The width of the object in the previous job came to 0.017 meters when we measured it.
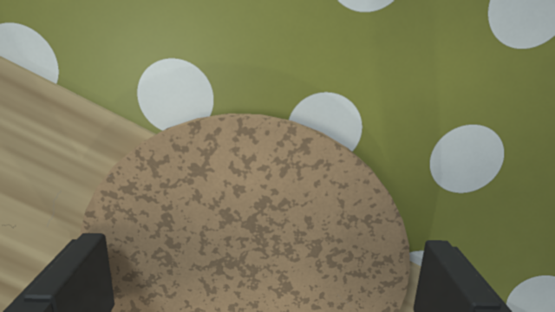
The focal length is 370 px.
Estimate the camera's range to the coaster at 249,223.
0.106 meters
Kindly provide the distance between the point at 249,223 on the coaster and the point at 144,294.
0.042 meters
